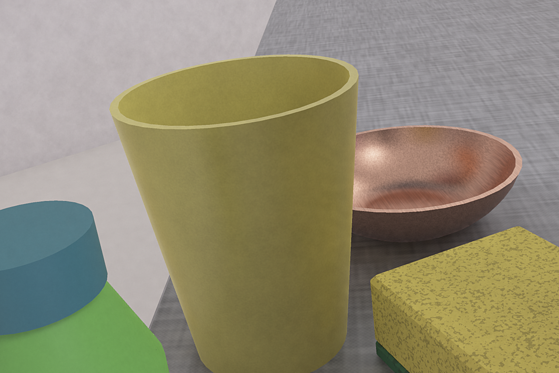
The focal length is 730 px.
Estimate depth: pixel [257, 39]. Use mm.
3617

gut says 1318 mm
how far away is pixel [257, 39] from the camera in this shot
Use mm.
3617

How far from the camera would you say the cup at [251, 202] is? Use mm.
230

